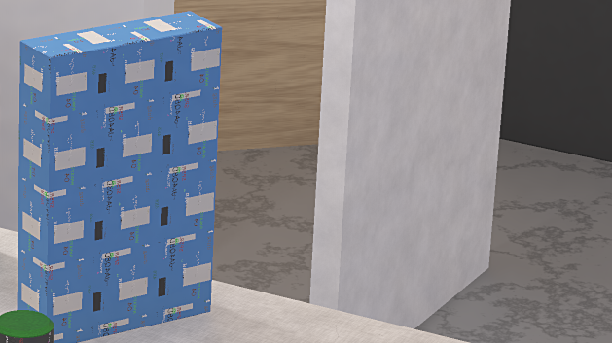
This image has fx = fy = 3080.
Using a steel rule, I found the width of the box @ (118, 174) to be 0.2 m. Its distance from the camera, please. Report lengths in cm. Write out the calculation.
True size ≈ 20.0 cm (as stated)
Edge pixels: (18, 178), (215, 180)
Size in the image = sqrt((215 - 18)^2 + (180 - 178)^2) = 197 px
Distance from the camera = focal length * true size / size in the image = 3080 * 20.0 / 197 = 312.7 cm
